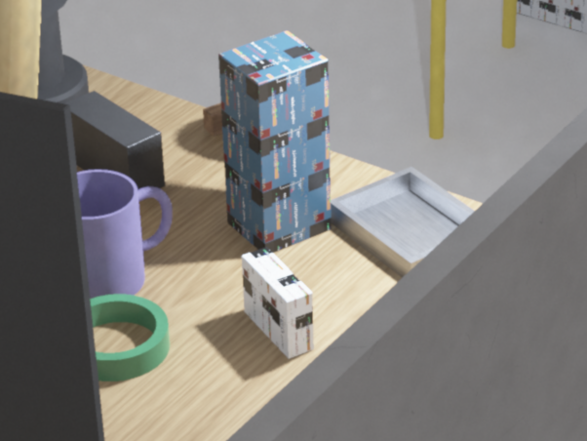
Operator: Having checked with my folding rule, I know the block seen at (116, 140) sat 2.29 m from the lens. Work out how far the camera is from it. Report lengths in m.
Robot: 2.29m
